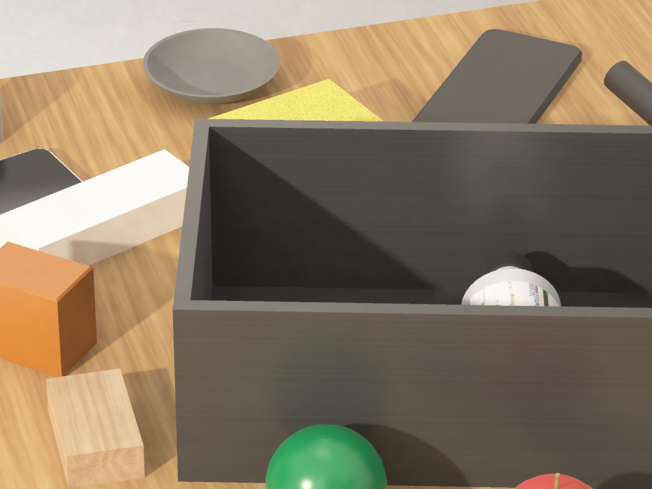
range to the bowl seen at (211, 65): 1.91 m
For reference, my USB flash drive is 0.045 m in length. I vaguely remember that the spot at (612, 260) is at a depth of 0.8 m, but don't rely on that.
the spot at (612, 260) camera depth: 1.67 m
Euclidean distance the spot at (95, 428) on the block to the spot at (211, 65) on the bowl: 0.45 m
